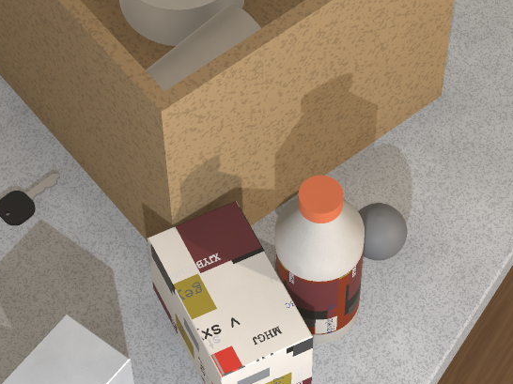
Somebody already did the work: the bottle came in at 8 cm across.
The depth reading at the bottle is 173 cm.
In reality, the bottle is 8 cm wide.
